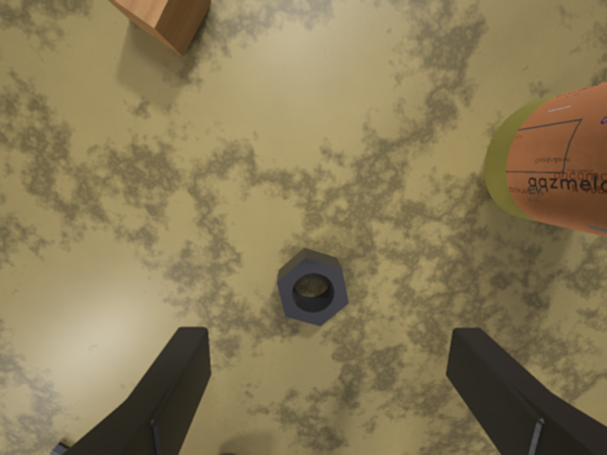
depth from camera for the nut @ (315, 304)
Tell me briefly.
Estimated at 14.3 centimeters.

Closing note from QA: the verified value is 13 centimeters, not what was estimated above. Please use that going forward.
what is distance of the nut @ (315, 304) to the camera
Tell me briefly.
It's 13 centimeters away.

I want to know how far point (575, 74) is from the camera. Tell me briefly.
12 centimeters.

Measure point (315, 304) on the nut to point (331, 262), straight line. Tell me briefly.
2.3 centimeters

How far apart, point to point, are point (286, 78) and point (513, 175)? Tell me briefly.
It comes to 10.1 centimeters.

